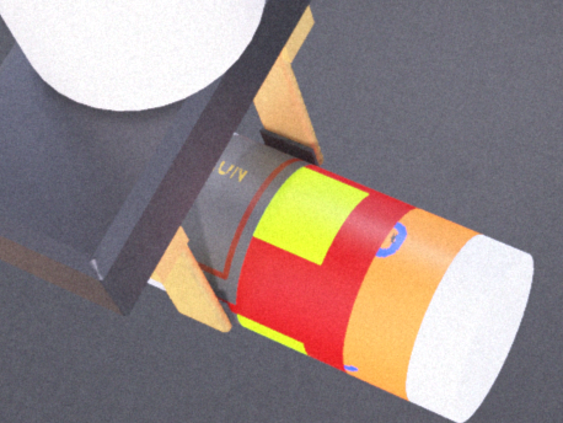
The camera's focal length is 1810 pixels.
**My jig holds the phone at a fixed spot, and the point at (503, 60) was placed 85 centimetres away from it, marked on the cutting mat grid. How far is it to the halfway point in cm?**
42.5 centimetres.

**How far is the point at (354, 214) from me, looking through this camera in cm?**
Approx. 52.2 centimetres.

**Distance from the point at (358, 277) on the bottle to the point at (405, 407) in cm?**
Approx. 28.1 centimetres.

